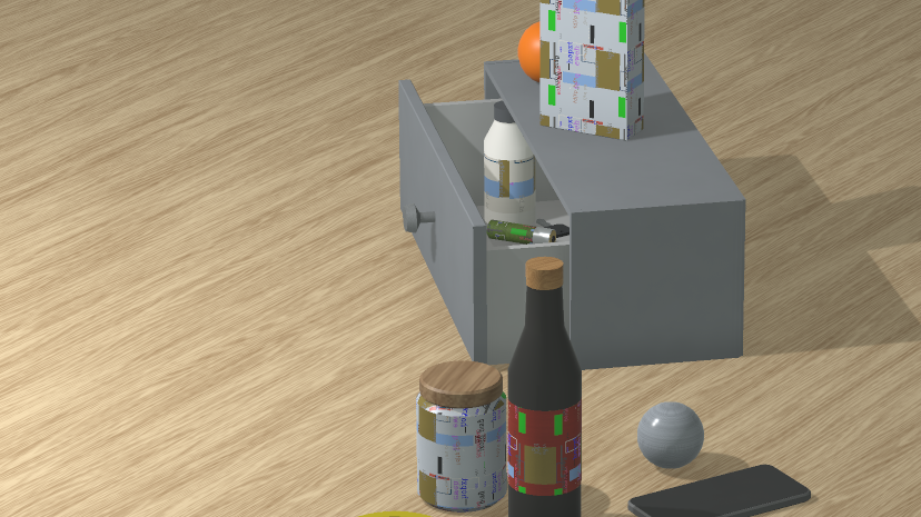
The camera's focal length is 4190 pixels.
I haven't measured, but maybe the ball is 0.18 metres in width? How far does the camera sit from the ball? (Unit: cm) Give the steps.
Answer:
Real size: about 5.5 cm
Opposite edges: (637, 435), (703, 435)
Size in pixels = 703 - 637 = 66 px
Depth = focal length * real size / size in pixels = 4190 * 5.5 / 66 = 349.2 cm
